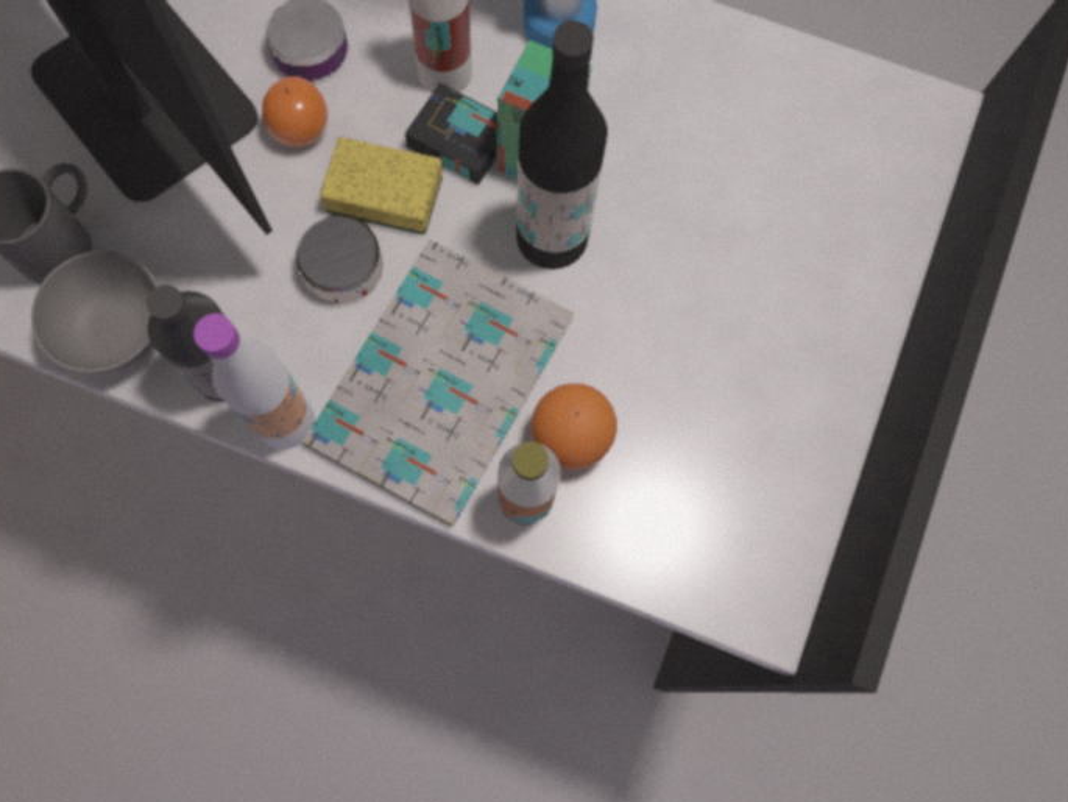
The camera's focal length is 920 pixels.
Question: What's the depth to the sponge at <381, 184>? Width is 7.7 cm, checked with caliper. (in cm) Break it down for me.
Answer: Physical span: about 7.7 cm (your figure)
Edges: (372, 221), (389, 148)
Span in the image = sqrt((389 - 372)^2 + (221 - 148)^2) = 75 px
Depth = focal length * physical span / span in the image = 920 * 7.7 / 75 = 94.5 cm
